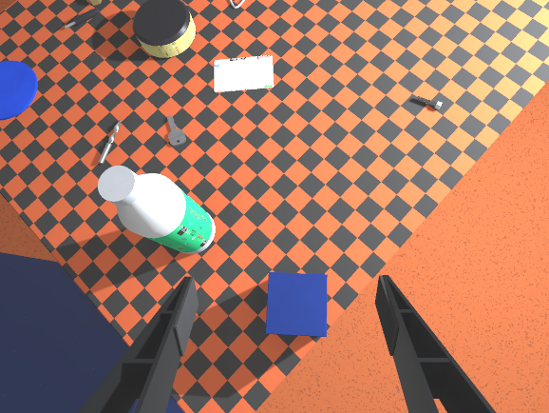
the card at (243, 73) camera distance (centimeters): 52
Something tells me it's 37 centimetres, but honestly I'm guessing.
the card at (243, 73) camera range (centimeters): 52
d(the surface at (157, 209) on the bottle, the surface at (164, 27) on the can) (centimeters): 33
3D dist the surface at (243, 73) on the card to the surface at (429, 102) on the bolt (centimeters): 26
